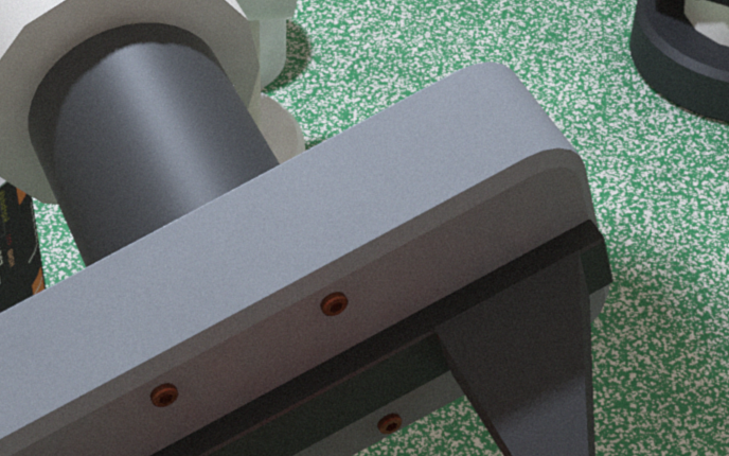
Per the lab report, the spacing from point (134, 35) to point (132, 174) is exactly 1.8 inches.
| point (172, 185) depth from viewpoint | 13.6 inches |
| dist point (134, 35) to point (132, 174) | 1.8 inches |
